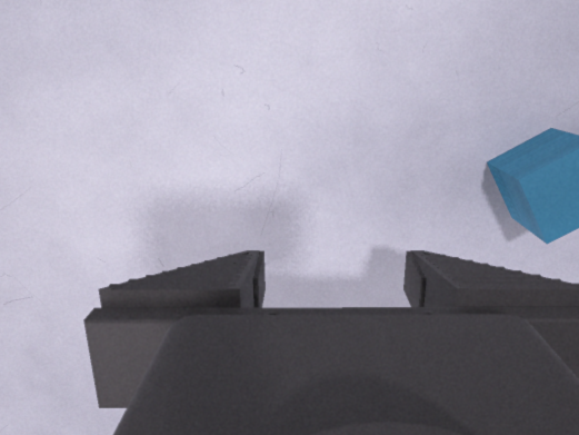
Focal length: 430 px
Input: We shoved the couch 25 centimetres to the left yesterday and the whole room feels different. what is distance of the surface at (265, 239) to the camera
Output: around 18.9 centimetres
